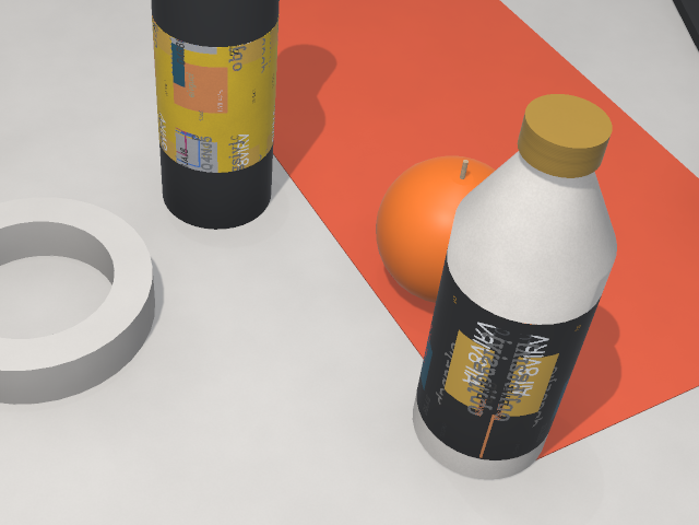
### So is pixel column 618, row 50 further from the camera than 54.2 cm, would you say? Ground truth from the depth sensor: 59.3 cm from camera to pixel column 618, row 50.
yes

